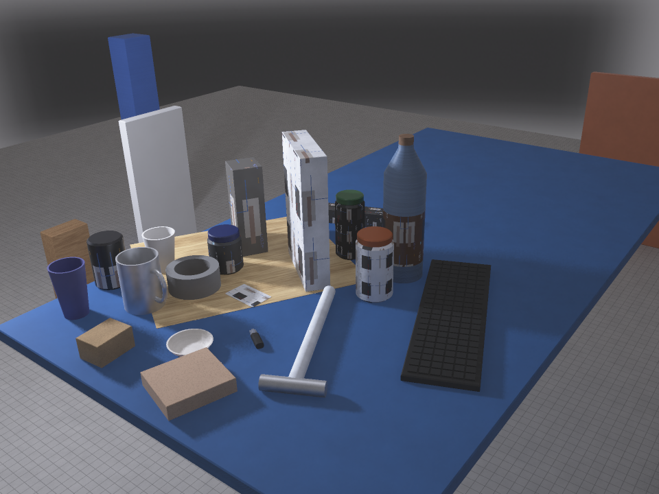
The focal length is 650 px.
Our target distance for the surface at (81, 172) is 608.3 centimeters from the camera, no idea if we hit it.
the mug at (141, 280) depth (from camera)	127.3 centimeters
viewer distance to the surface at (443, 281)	136.5 centimeters
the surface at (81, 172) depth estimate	491.5 centimeters
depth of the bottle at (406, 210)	132.2 centimeters
